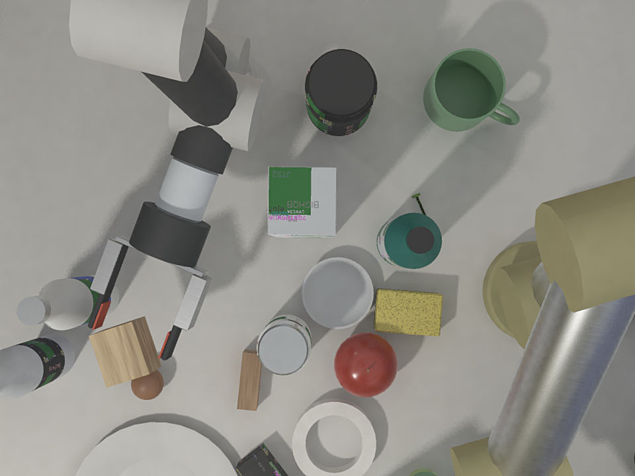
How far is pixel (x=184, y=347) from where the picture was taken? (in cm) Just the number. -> 100.1
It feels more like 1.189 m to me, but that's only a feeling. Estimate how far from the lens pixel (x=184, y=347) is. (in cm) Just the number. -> 100.1
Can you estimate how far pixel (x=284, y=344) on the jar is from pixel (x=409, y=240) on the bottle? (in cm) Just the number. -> 20.2
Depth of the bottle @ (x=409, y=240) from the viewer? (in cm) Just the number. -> 81
